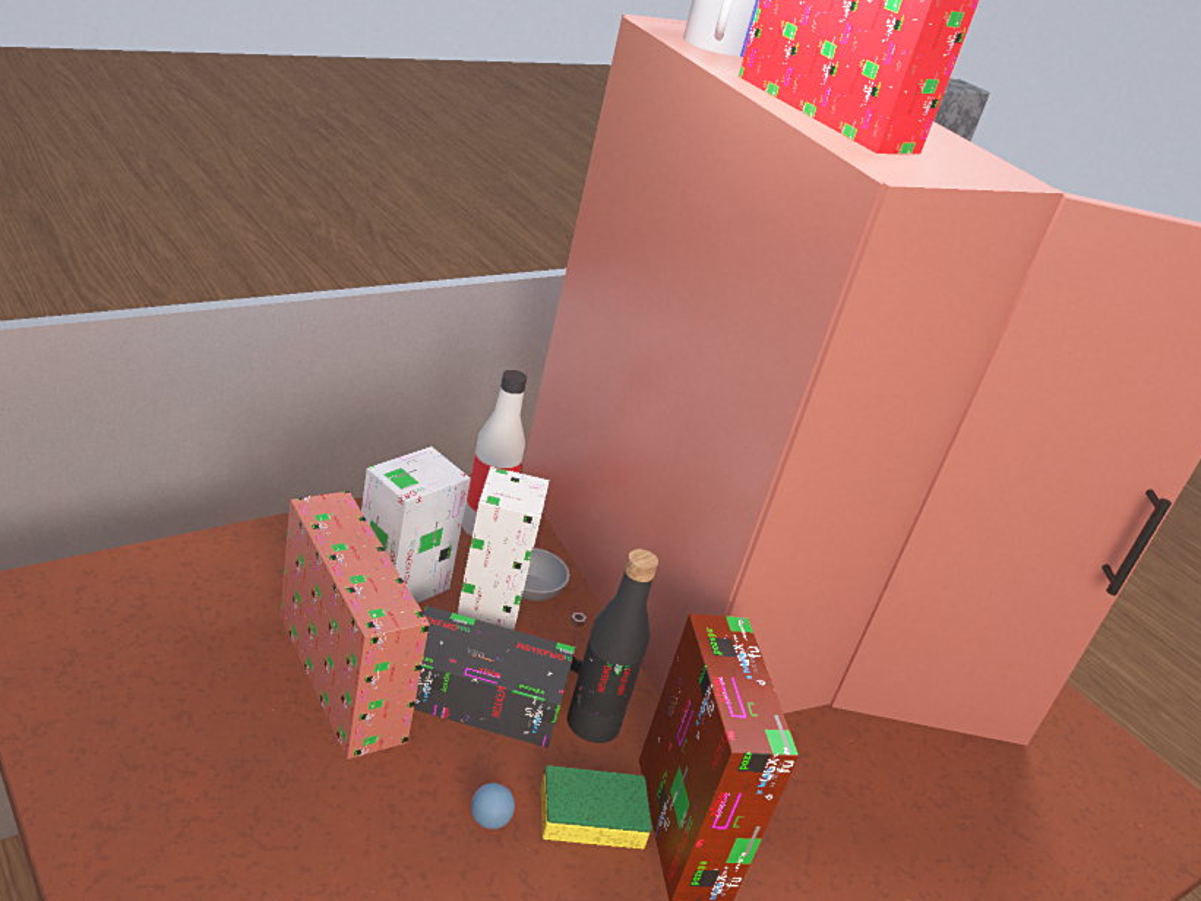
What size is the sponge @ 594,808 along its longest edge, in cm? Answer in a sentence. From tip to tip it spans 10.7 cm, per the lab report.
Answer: Along its longest axis, the sponge @ 594,808 measures 10.7 cm.
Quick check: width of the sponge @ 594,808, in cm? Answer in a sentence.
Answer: Measured across, the sponge @ 594,808 comes to 7.1 cm.
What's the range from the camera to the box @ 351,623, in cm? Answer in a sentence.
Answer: Along the camera's viewing axis, the box @ 351,623 is 107 cm out.
